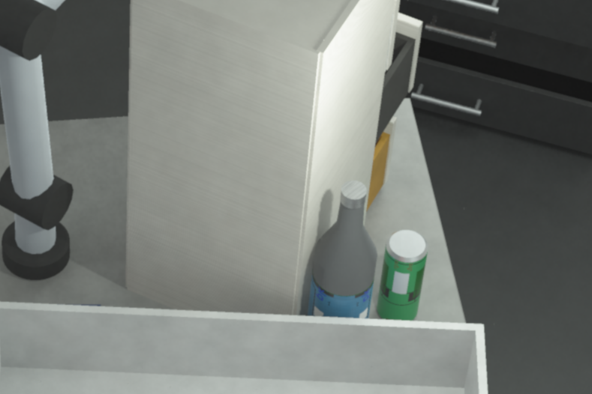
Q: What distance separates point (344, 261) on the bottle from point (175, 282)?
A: It comes to 0.26 metres.
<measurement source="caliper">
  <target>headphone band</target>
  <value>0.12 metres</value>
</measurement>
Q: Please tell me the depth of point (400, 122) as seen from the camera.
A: 3.24 metres.
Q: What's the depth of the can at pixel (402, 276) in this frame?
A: I'd estimate 2.92 metres.
